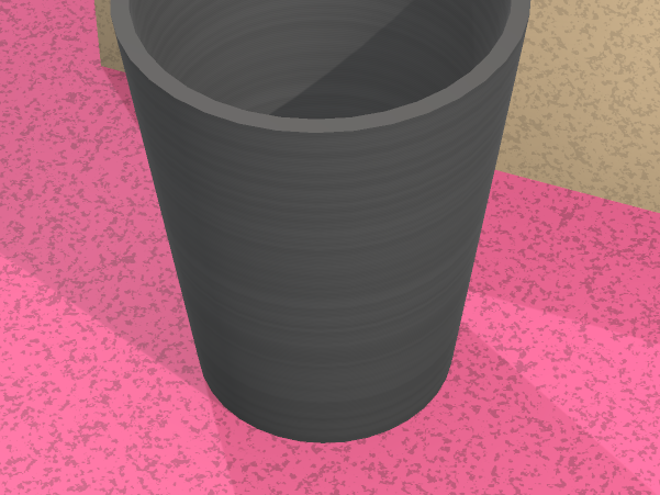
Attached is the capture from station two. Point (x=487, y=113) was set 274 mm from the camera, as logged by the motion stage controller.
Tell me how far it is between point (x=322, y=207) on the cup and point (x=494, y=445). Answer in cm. Roughly 5.5 centimetres
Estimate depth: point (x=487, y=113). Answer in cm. 27.4 centimetres
